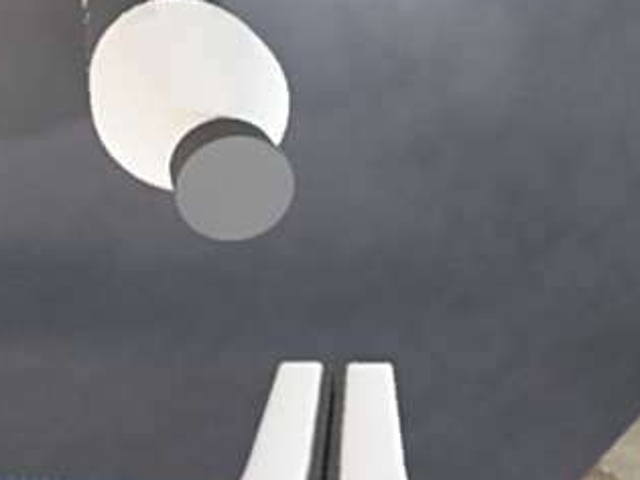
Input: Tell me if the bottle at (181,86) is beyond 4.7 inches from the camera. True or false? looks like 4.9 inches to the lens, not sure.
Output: True
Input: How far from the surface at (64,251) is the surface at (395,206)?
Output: 8.8 inches
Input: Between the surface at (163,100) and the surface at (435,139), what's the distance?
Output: 10.9 inches
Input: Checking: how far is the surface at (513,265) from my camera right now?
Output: 20.1 inches
